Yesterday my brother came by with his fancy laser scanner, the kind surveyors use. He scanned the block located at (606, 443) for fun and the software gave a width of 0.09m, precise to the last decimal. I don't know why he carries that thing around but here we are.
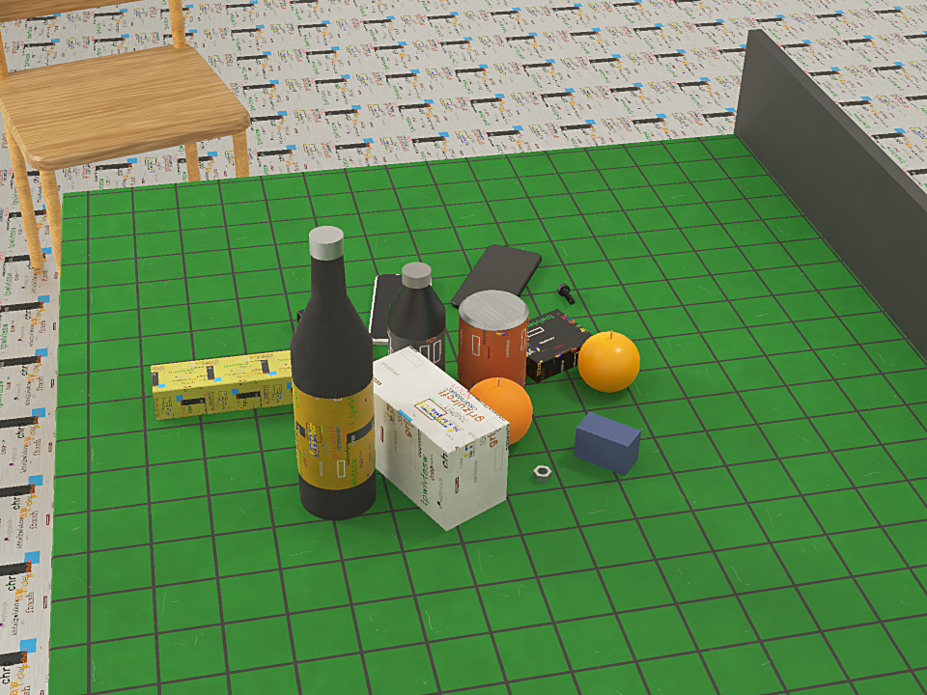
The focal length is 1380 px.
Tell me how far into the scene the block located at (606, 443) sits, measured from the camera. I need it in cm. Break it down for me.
Real span = 9.0 cm (as stated)
Edge pixels: (575, 432), (637, 454)
Apparent span = sqrt((637 - 575)^2 + (454 - 432)^2) = 66 px
Distance = focal length * real span / apparent span = 1380 * 9.0 / 66 = 188.2 cm
